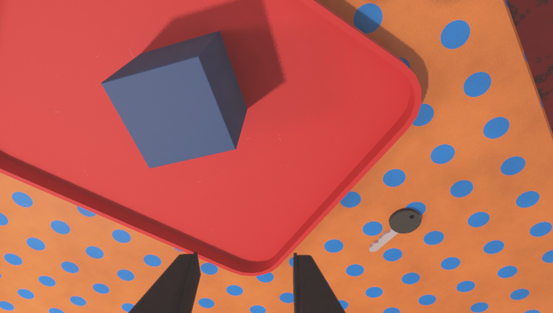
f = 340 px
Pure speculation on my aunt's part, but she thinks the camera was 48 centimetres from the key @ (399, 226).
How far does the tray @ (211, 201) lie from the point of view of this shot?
27.5 centimetres
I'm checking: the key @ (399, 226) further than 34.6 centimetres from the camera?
no
